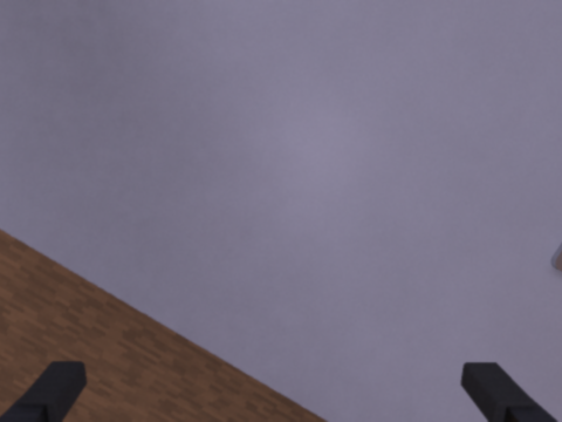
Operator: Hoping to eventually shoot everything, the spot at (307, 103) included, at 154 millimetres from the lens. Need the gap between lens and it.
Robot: 204 millimetres
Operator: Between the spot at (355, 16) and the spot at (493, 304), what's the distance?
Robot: 187 millimetres
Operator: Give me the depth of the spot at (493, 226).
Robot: 226 millimetres
